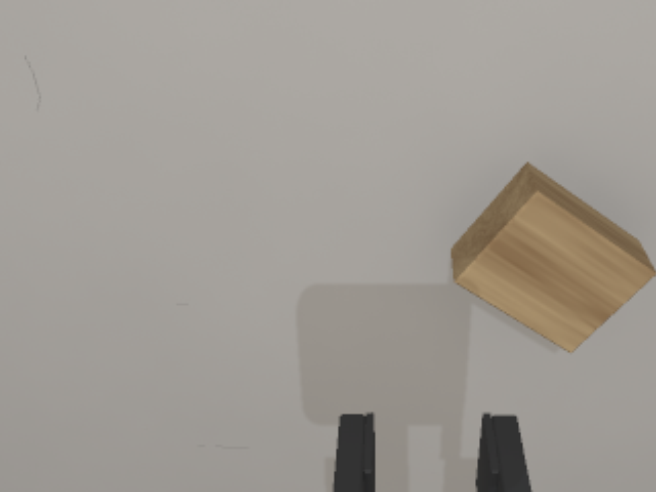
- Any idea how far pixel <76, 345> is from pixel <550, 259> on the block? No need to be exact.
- 16 cm.
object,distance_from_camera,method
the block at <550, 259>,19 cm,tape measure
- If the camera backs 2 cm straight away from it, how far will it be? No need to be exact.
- 21 cm.
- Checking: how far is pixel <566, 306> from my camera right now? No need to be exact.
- 20 cm.
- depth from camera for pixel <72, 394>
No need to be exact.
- 26 cm.
